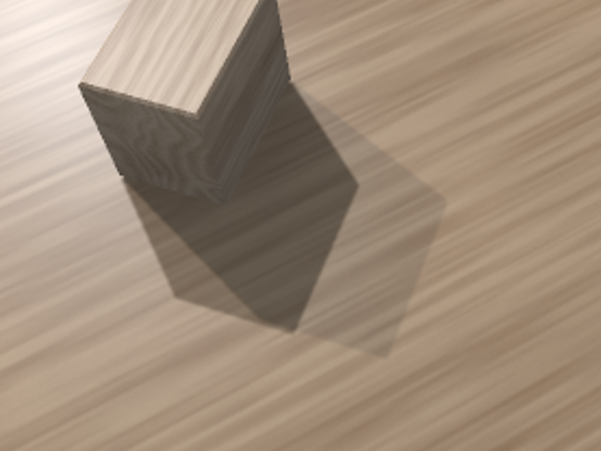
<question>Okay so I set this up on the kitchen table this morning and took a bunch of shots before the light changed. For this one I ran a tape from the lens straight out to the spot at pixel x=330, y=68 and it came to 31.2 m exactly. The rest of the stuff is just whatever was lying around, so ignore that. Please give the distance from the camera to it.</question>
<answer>That 31.2 m doesn't fit this picture. I'd estimate 31.2cm.</answer>
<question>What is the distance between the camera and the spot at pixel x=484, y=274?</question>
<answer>26.8cm</answer>
